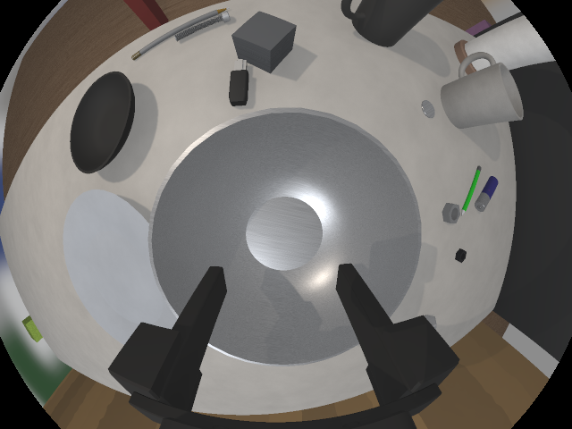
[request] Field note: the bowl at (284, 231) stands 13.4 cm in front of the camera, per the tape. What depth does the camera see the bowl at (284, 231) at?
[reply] No need to estimate: it's 13.4 cm.
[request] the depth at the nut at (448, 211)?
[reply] Depth: 13.7 cm.
